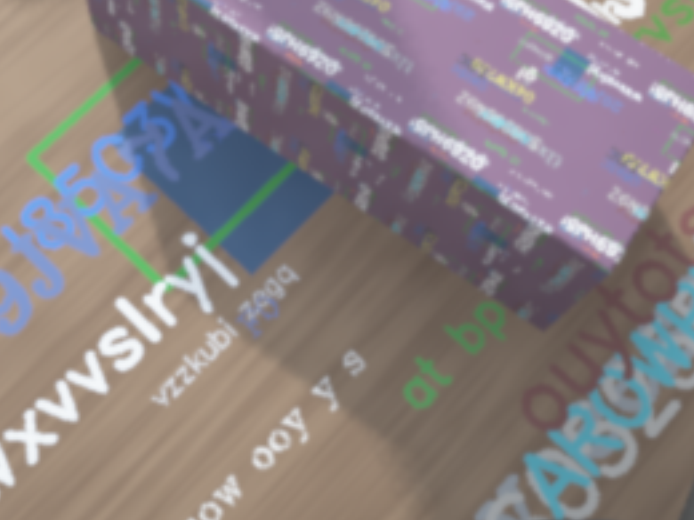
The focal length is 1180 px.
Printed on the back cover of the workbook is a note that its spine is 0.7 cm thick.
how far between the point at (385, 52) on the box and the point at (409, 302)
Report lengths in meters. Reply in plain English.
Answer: The point at (385, 52) on the box and the point at (409, 302) are 0.094 m apart.
